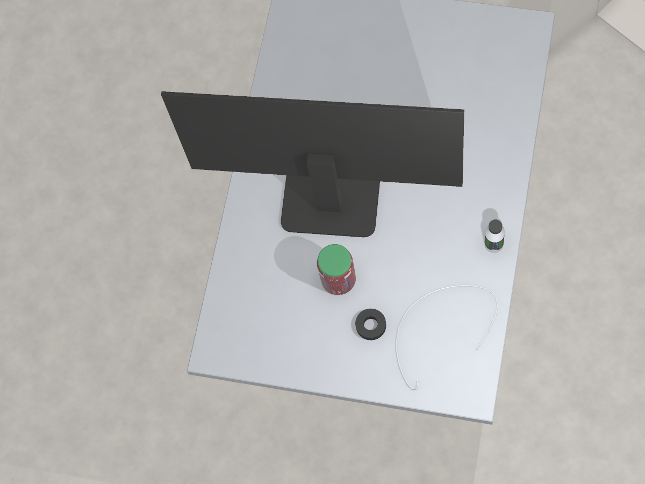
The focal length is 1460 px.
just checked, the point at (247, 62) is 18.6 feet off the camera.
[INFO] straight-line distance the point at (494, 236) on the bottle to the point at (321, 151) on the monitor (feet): 1.8
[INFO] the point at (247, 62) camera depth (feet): 18.6
